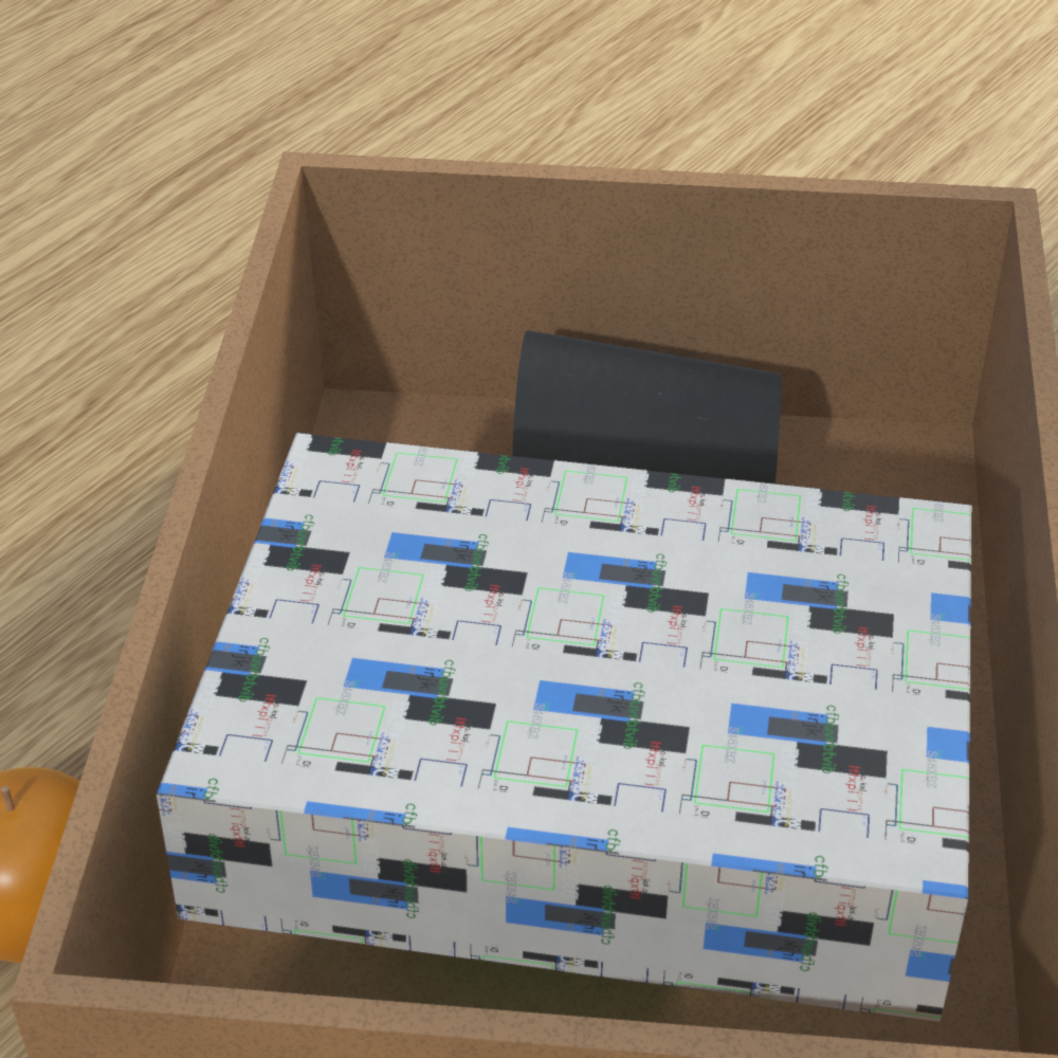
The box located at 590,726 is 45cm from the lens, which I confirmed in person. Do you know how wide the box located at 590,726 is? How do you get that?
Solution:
Distance = 45.0 cm (your figure)
Endpoints: (208, 662), (968, 765)
Size in pixels = √((968 - 208)² + (765 - 662)²) = 767 px
Focal length ≈ 2090 px
Real size = distance × size in pixels / focal length = 45.0 × 767 / 2090 = 16.5 cm
